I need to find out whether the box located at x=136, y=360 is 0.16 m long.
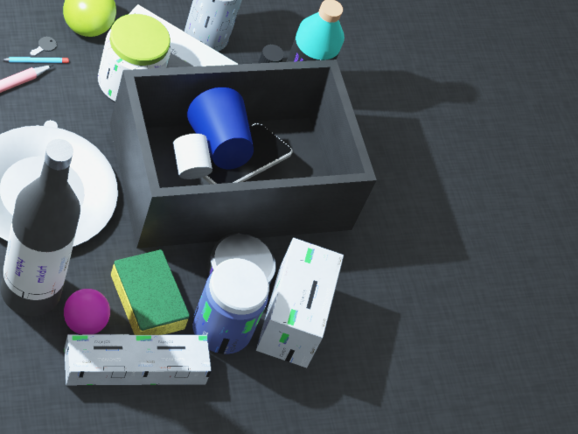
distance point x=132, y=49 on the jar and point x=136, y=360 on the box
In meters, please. about 0.43 m
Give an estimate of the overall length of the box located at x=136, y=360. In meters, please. about 0.18 m
